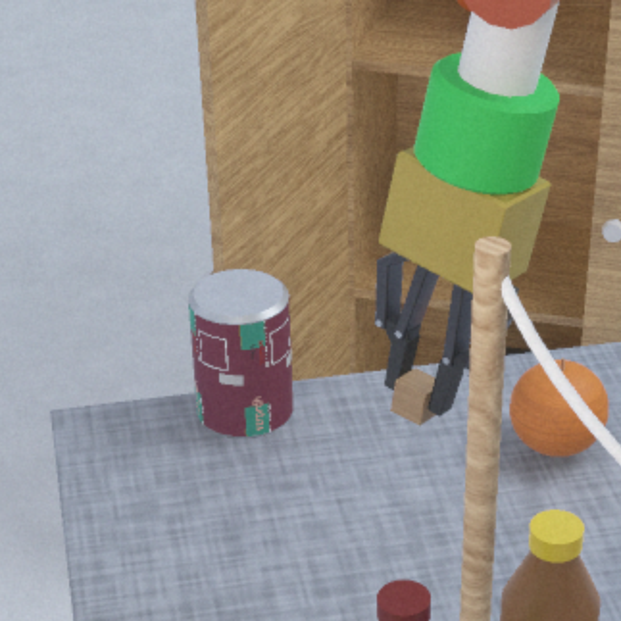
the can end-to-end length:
125 mm
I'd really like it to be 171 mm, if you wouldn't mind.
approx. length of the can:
125 mm
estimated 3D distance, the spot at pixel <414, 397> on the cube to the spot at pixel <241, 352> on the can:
238 mm
